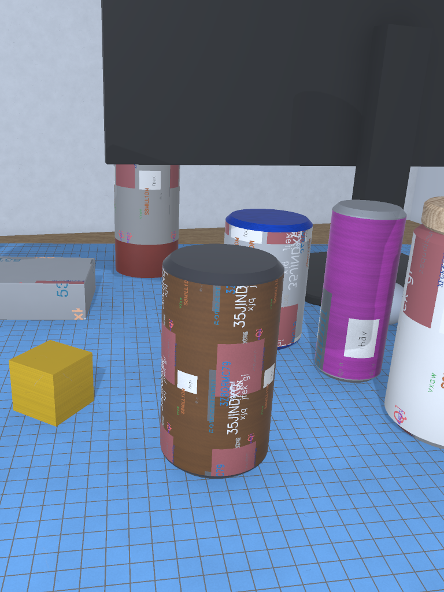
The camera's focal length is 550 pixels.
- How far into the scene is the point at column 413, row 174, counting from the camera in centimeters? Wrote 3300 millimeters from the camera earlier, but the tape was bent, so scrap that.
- 445.7 cm.
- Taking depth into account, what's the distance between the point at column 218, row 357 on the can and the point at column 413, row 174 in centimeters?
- 456.7 cm.
